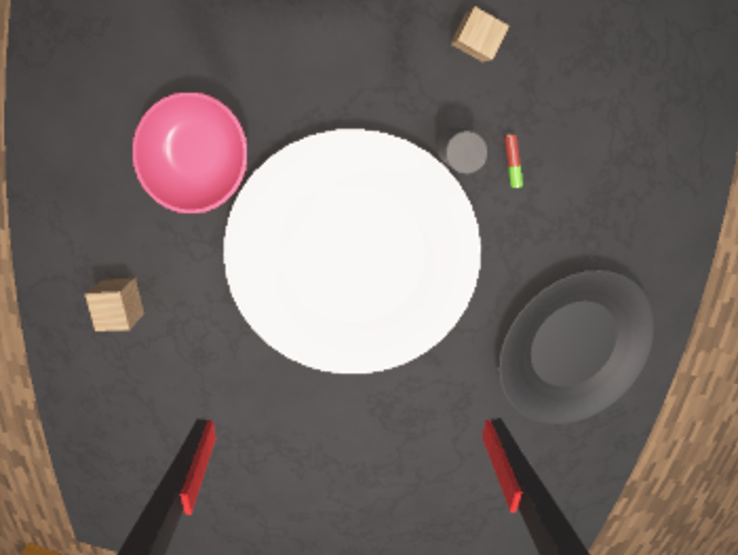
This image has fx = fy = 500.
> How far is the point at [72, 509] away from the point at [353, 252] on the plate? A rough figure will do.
They're about 52cm apart.
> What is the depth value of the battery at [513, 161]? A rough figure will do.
I'd say 39cm.
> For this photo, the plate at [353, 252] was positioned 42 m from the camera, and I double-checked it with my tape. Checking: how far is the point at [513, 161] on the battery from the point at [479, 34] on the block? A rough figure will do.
It's about 11cm.
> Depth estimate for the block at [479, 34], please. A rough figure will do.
It's roughly 34cm from the lens.
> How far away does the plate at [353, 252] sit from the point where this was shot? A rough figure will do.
It looks closer to 42cm, so I'd double-check that 42 m.
